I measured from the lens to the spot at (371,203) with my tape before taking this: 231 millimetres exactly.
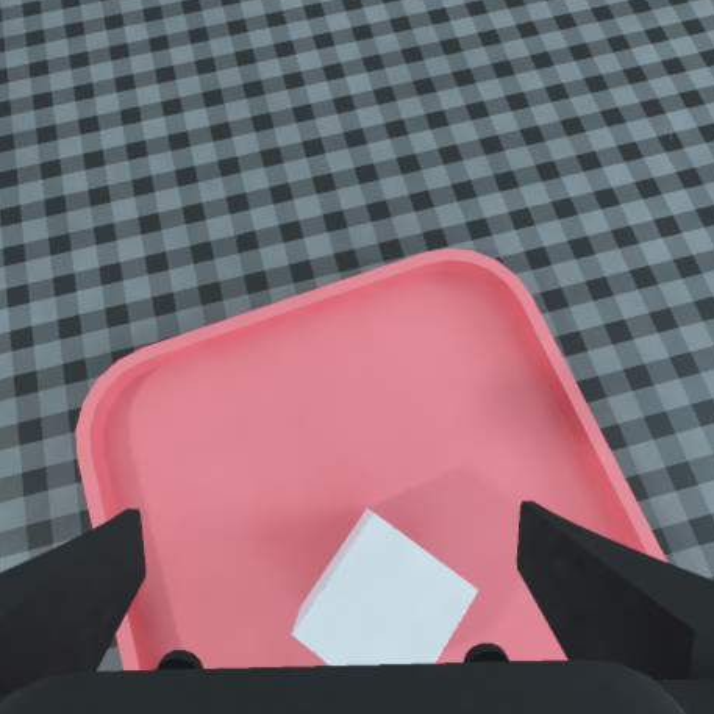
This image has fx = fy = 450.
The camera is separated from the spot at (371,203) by 231 millimetres.
